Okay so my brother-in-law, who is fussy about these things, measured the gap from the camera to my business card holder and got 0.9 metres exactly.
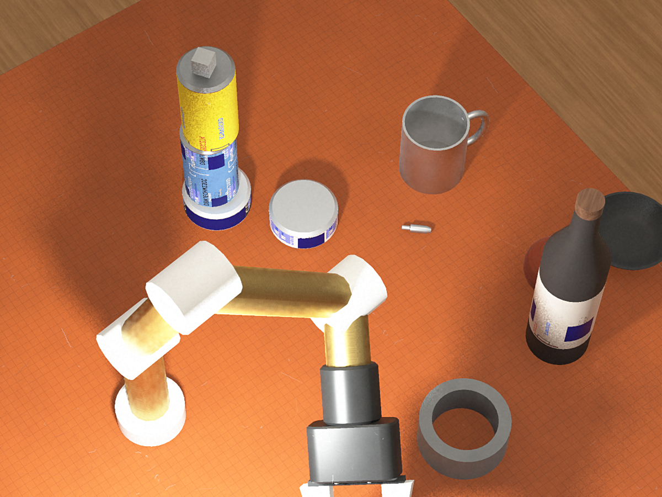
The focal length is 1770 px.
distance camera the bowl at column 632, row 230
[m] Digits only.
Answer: 2.2
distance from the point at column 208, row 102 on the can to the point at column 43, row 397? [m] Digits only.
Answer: 0.4
